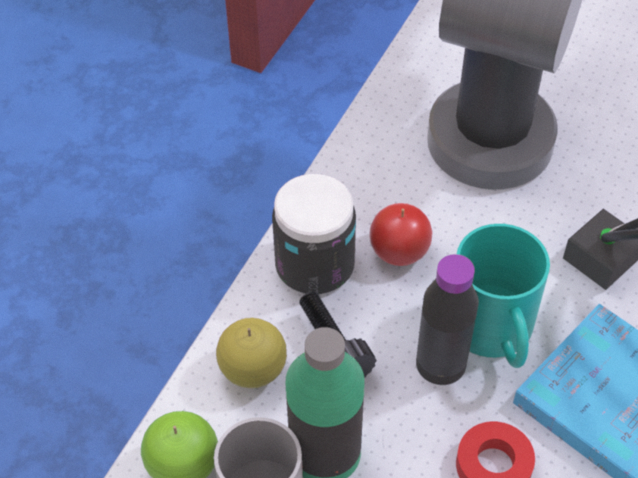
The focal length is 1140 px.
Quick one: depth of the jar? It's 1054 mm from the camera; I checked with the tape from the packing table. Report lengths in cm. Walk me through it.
Depth = 105.4 cm (as stated)
There's nothing to calculate: the depth is 105.4 cm.
